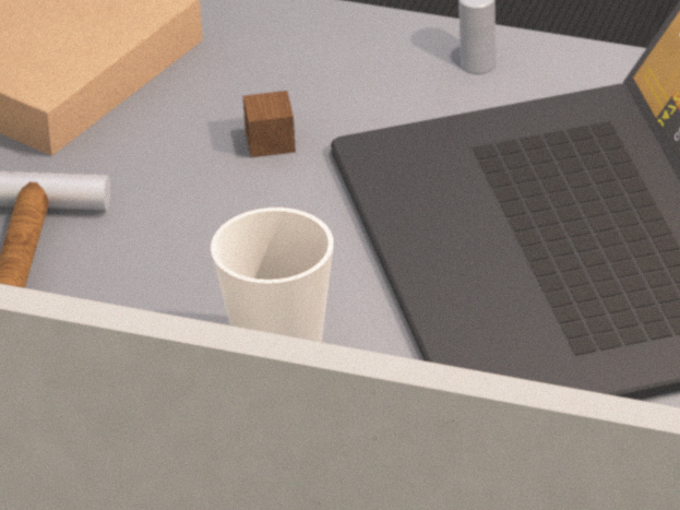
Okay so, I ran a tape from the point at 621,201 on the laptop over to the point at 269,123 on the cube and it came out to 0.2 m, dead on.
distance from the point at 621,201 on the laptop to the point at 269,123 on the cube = 0.2 m.
